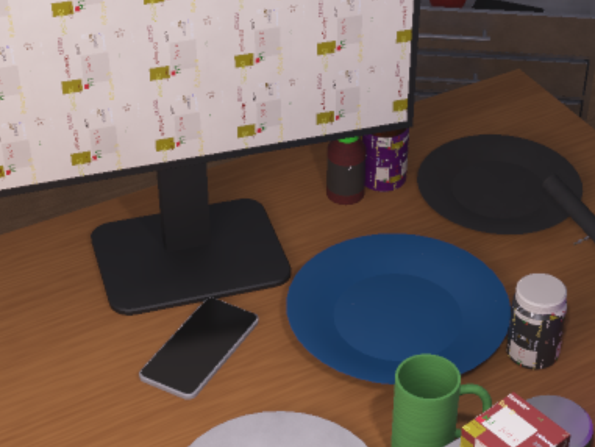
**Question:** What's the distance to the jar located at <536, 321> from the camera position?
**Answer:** The jar located at <536, 321> sits about 4.9 feet away.

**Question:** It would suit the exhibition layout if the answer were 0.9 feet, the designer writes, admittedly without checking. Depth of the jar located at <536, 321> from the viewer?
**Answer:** Close to 4.9 feet.

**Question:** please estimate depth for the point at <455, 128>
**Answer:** It's about 6.3 feet away.

